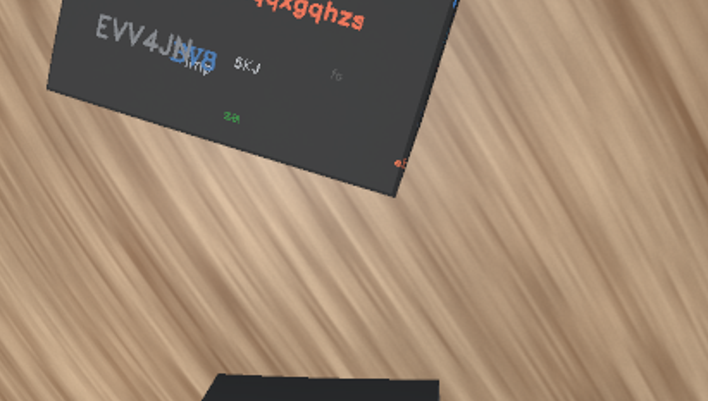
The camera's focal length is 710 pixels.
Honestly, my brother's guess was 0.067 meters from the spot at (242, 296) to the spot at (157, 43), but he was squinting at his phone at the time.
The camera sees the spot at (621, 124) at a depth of 0.186 meters.
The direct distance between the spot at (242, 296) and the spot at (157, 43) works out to 0.116 meters.
